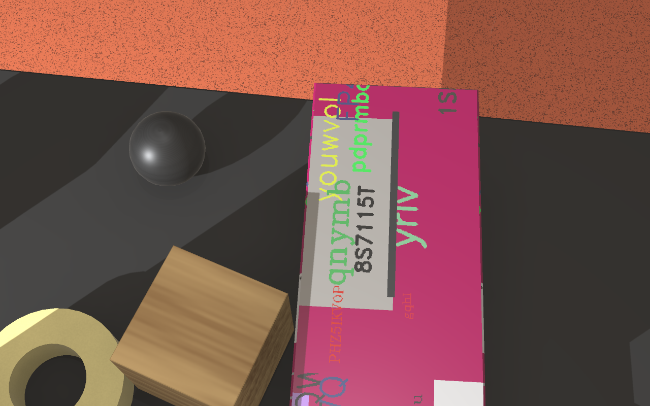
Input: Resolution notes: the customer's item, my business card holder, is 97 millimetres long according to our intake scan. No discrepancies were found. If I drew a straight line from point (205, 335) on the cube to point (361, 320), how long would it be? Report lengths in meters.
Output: 0.064
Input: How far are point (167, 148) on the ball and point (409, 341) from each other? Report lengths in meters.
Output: 0.149
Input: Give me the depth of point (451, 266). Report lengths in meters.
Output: 0.301
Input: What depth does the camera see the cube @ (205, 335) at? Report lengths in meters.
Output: 0.316
